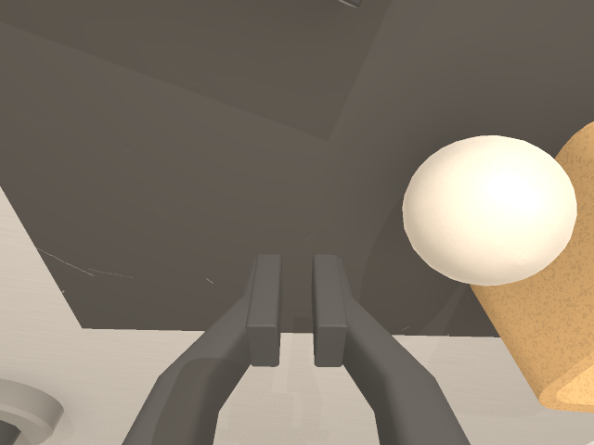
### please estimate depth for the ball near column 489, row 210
About 10.2 cm from the camera.

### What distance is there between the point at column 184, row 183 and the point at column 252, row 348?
About 8.8 cm, straight-line.

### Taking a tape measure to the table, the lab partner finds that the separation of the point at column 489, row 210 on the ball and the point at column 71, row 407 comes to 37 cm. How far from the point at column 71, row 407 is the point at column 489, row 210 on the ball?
It comes to 37 cm.

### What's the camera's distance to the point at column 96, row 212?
The depth is 16.3 cm.

